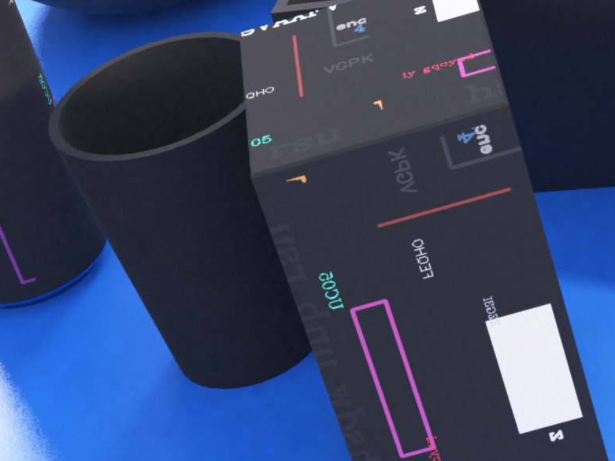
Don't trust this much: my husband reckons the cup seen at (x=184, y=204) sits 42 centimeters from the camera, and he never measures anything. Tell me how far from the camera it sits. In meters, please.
0.65
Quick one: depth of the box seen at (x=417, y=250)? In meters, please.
0.574
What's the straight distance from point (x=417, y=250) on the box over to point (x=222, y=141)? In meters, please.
0.091
